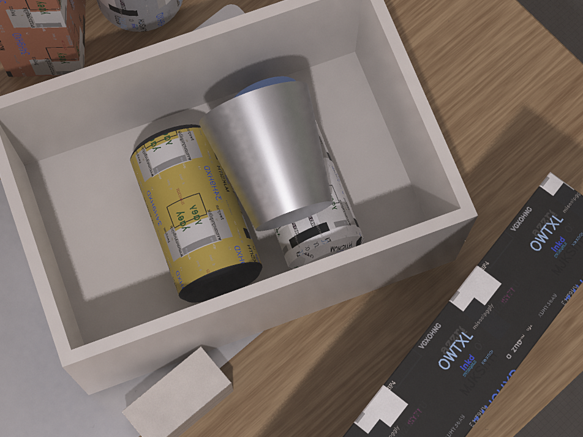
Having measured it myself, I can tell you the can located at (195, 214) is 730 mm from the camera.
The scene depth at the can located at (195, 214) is 730 mm.
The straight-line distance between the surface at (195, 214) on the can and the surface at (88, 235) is 87 mm.
